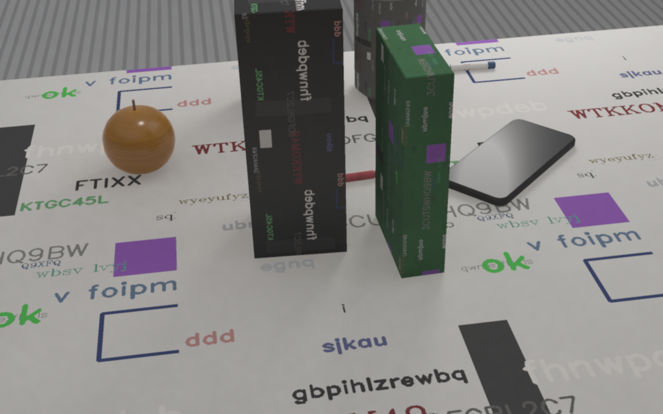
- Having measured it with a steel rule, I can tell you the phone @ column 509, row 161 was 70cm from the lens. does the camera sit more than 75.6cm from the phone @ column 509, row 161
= No
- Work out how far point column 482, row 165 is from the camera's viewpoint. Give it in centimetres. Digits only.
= 69.7
